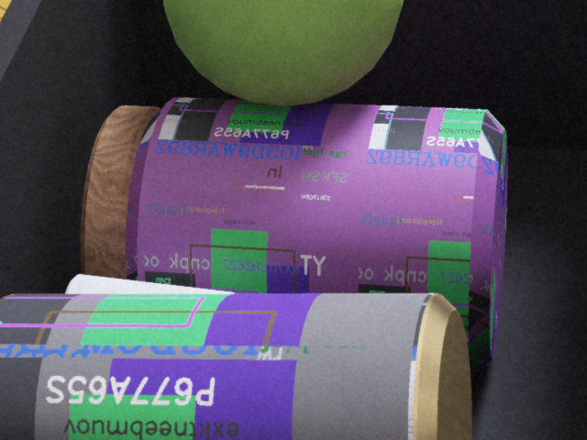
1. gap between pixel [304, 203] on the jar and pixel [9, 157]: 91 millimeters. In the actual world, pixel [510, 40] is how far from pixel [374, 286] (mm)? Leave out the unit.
149
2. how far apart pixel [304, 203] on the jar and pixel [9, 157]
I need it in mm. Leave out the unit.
91
